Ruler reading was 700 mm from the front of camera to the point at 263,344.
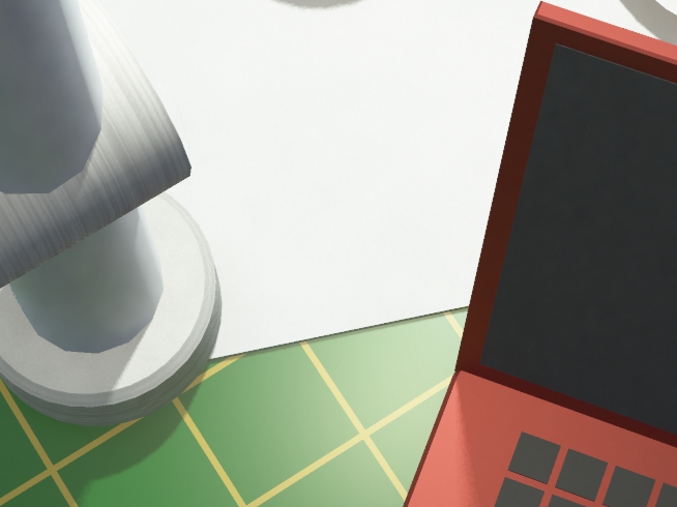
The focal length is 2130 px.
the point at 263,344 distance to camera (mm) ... 700
